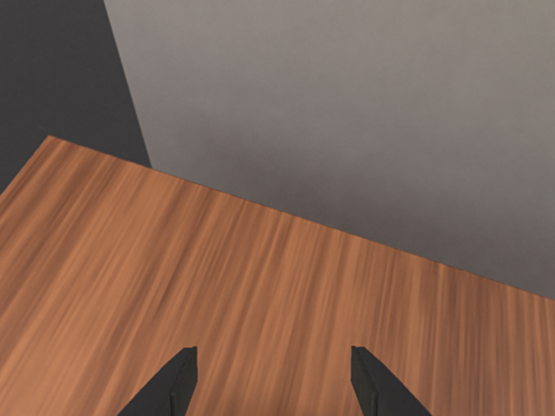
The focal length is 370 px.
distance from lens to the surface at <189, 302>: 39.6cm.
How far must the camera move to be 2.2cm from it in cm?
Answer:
37.4cm
